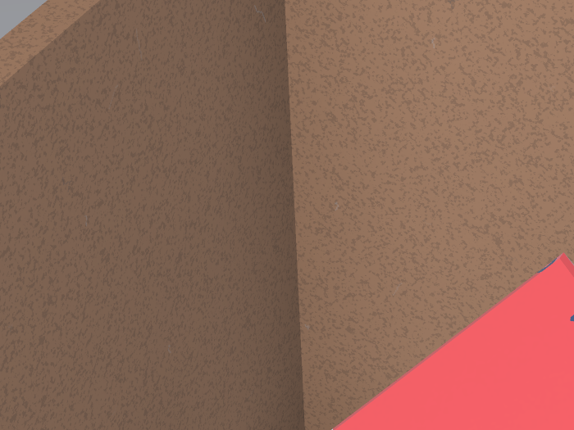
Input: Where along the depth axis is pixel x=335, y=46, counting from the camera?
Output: 0.38 m.
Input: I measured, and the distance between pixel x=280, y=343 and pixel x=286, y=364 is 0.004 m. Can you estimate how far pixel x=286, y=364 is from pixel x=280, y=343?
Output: 0.004 m.
